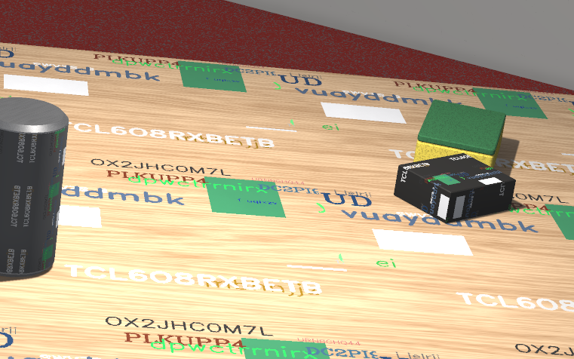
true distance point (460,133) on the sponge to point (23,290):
0.51 m.
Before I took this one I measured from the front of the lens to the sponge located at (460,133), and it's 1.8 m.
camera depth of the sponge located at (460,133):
1.8 m.
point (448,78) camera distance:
4.79 m.
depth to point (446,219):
1.68 m.
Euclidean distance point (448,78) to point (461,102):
2.81 m.
